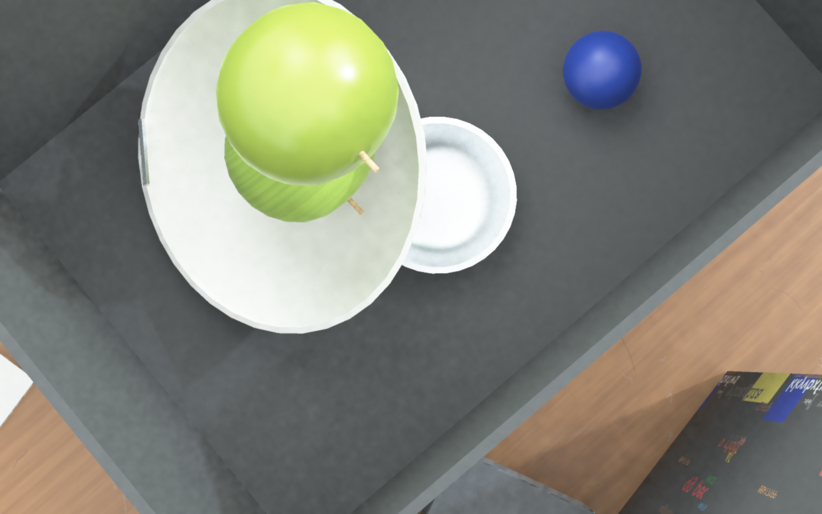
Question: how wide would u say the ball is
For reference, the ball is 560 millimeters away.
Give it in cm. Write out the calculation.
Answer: Distance = 56.0 cm (your figure)
Edge pixels: (563, 70), (641, 70)
Span in the image = 641 - 563 = 78 px
Focal length ≈ 1120 px
Real span = distance * span in the image / focal length = 56.0 * 78 / 1120 = 3.9 cm
